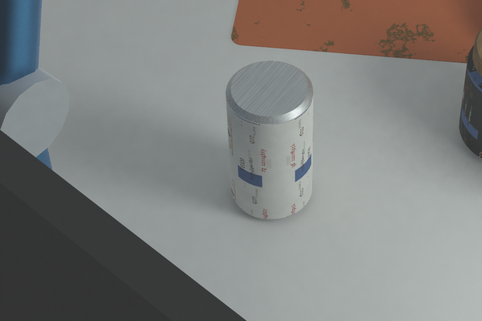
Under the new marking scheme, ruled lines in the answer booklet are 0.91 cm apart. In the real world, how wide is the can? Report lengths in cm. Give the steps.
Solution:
Distance ≈ 103.3 cm
Opposite edges: (228, 140), (312, 140)
Size in the image = 312 − 228 = 84 px
Focal length ≈ 1340 px
Physical size = distance × size in the image / focal length = 103.3 × 84 / 1340 = 6.5 cm
